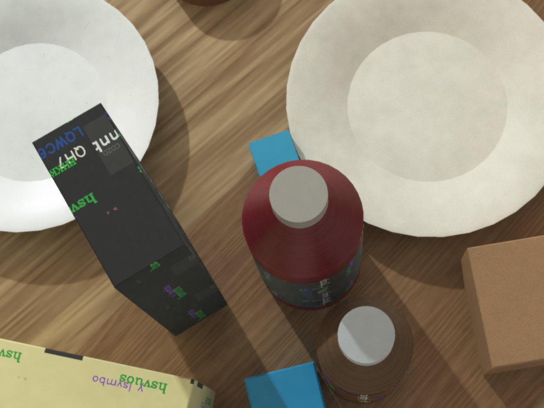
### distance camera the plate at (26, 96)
I'd estimate 724 mm.

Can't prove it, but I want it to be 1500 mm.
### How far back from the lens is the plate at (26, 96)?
Depth: 724 mm.

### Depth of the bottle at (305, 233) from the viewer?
I'd estimate 537 mm.

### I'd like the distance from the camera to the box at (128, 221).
Around 505 mm.

